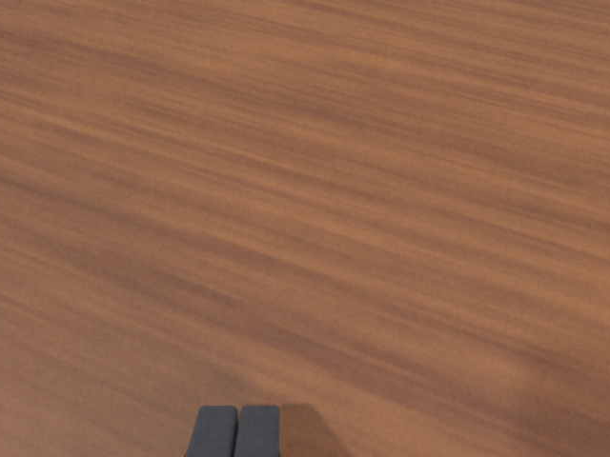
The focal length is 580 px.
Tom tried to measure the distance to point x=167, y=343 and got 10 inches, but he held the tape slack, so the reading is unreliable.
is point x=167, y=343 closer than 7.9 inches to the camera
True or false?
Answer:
true
